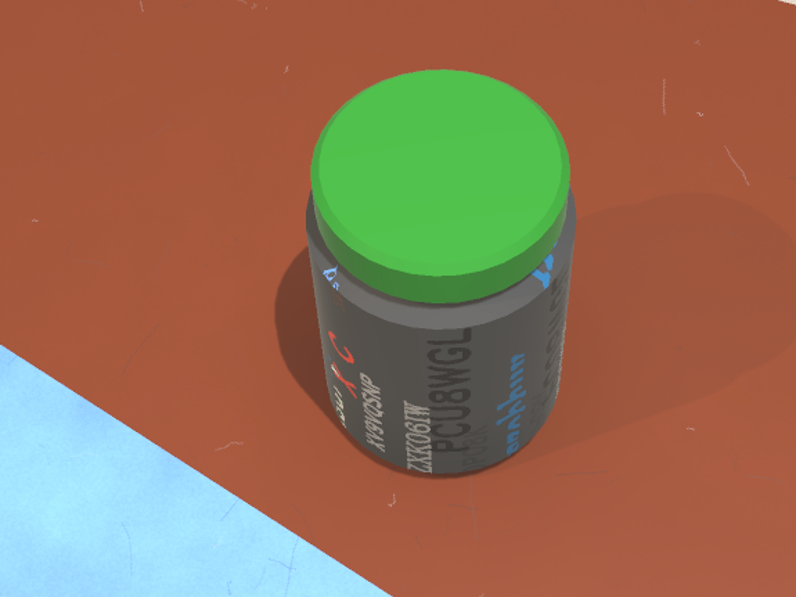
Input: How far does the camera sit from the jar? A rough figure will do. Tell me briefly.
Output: Roughly 36 cm.
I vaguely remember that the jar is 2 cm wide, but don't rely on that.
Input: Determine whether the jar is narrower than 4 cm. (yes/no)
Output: no
